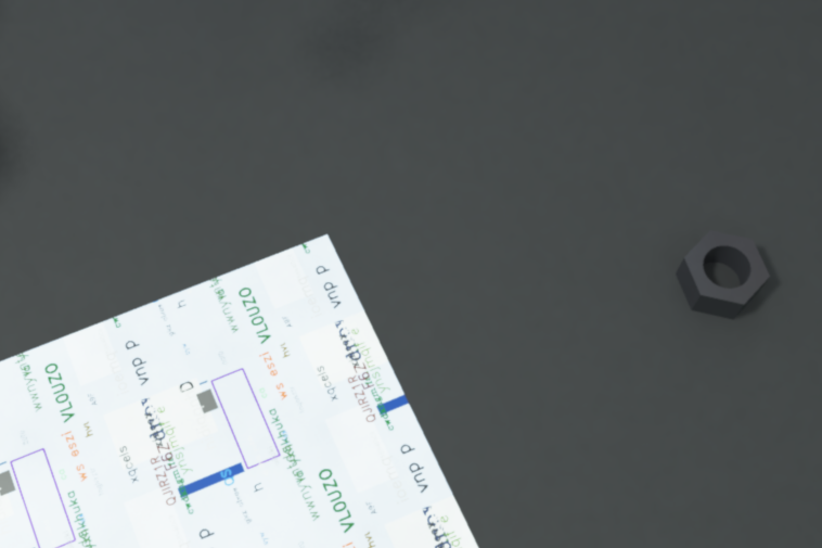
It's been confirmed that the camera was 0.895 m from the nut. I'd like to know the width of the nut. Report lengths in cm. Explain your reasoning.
Distance from the camera ≈ 89.5 cm (your figure)
Edges: (691, 308), (752, 241)
Size in the image = √((752 - 691)² + (308 - 241)²) = 91 px
Focal length ≈ 1310 px
Actual size = distance from the camera × size in the image / focal length = 89.5 × 91 / 1310 = 6.2 cm
